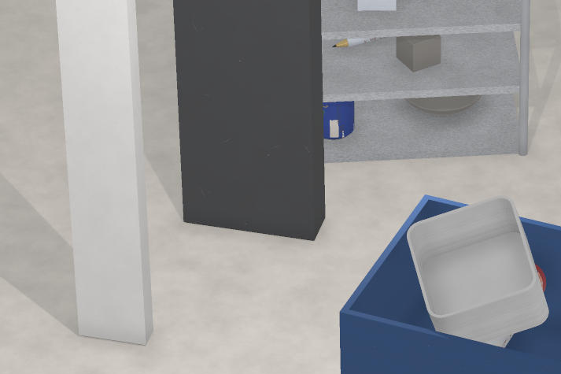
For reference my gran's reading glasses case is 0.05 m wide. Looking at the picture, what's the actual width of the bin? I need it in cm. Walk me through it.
Distance from the camera ~ 520.8 cm
Edge pixels: (422, 291), (532, 256)
Apparent size = sqrt((532 - 422)**2 + (291 - 256)**2) = 115 px
Focal length ~ 3800 px
True size = distance from the camera * apparent size / focal length = 520.8 * 115 / 3800 = 15.8 cm
